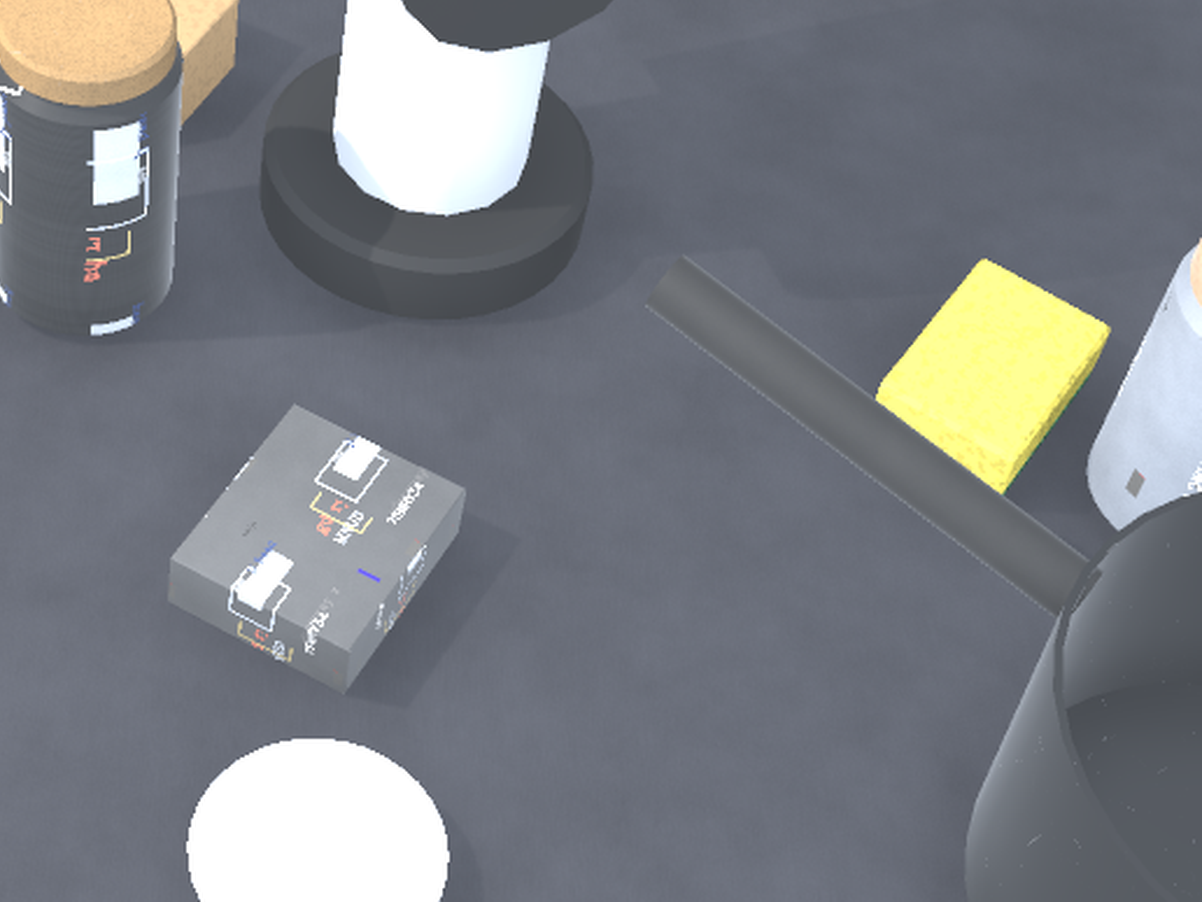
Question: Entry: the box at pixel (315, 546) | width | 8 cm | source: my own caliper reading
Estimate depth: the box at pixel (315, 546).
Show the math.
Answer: Real span = 8.0 cm (your figure)
Opposite edges: (222, 495), (412, 595)
Span in the image = √((412 - 222)² + (595 - 495)²) = 215 px
Focal length ≈ 2560 px
Depth = focal length · real span / span in the image = 2560 · 8.0 / 215 = 95.3 cm
